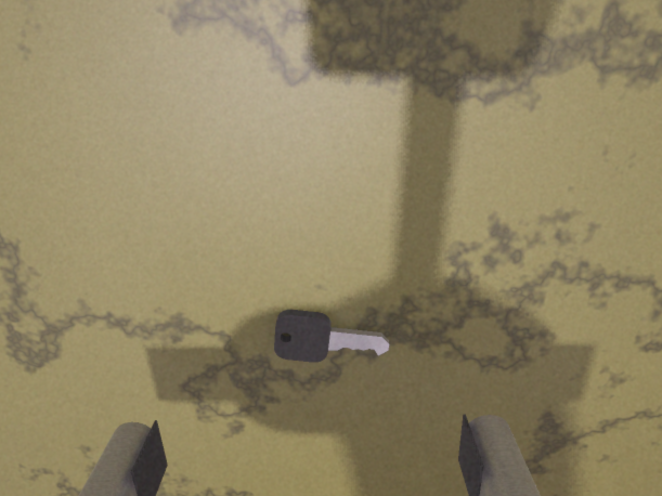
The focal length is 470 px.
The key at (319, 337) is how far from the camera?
0.159 meters

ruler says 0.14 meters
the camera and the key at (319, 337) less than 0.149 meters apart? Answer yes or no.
Yes

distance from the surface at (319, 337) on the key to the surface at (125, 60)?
0.088 meters

